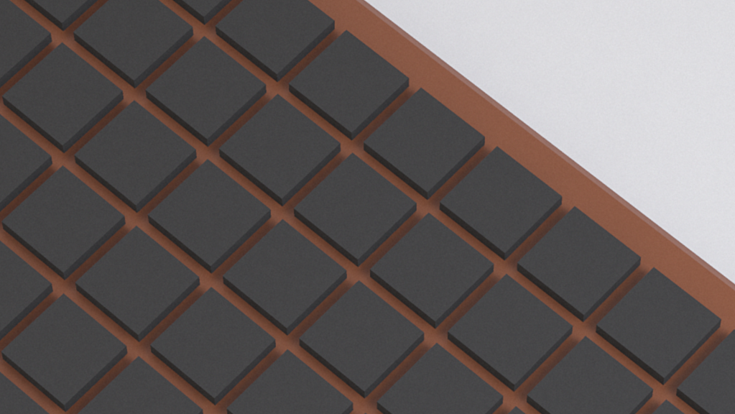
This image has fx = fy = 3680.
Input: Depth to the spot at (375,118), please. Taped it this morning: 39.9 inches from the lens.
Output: 39.9 inches.
